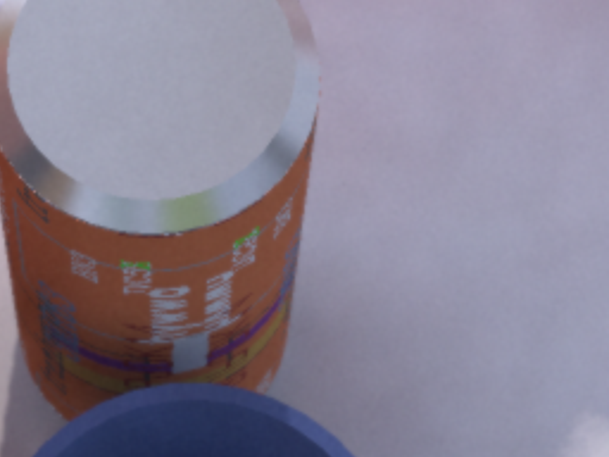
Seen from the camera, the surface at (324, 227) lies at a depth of 0.591 metres.
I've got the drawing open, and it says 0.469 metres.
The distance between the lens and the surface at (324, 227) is 0.469 metres.
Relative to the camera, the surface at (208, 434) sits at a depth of 0.405 metres.
